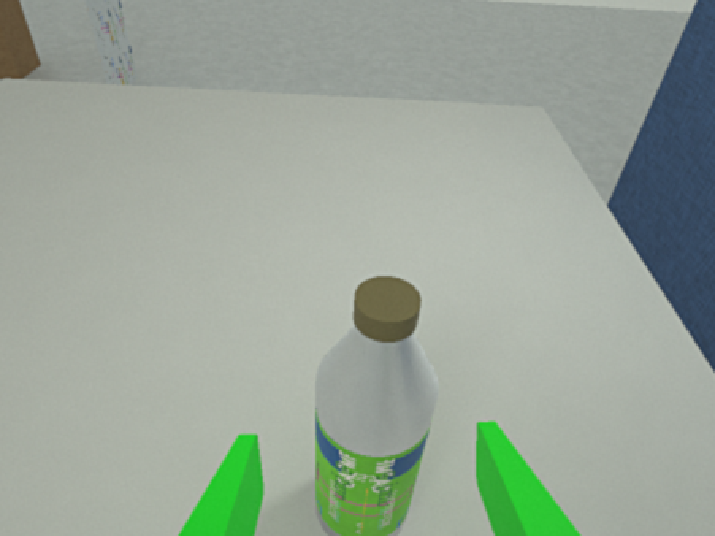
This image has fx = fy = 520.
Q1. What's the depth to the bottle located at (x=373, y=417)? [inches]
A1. 9.6 in

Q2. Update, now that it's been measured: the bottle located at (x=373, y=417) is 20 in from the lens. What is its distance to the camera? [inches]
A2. 20 in

